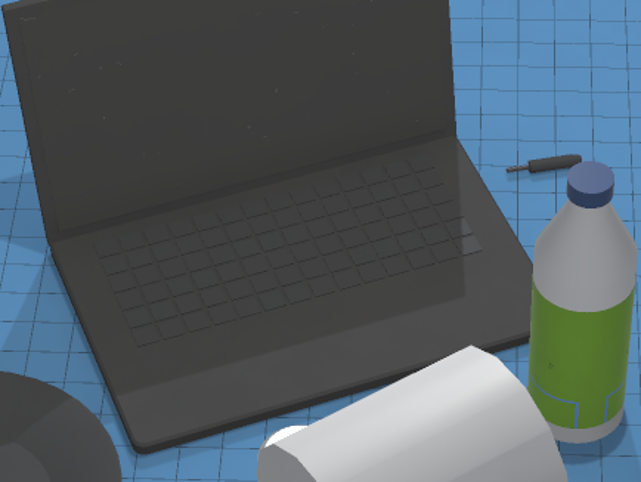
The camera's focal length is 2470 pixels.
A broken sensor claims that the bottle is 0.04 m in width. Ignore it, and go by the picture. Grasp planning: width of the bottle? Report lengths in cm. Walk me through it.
Distance ≈ 162.2 cm
Endpoints: (532, 299), (633, 304)
Span in pixels = √((633 - 532)² + (304 - 299)²) = 101 px
True span = distance · span in pixels / focal length = 162.2 · 101 / 2470 = 6.6 cm
